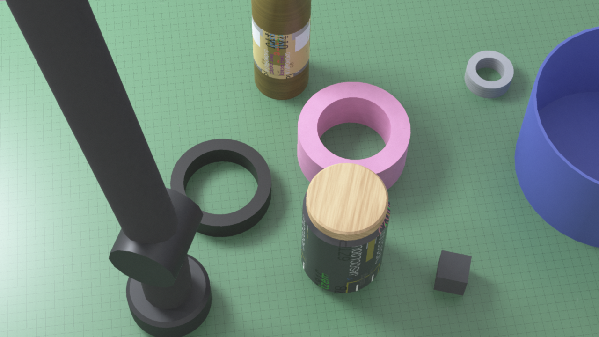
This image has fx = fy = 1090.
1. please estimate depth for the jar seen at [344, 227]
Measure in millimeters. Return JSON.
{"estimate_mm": 965}
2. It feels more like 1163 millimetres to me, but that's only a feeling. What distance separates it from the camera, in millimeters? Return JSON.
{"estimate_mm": 965}
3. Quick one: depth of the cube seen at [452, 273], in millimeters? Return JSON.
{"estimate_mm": 1051}
